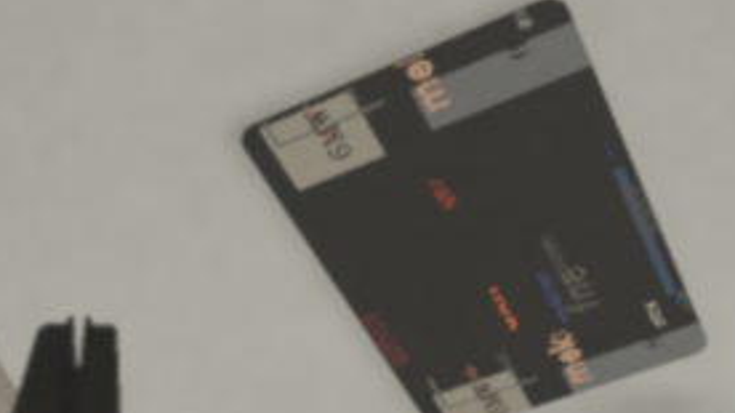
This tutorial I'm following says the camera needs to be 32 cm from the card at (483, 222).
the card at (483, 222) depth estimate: 20.6 cm
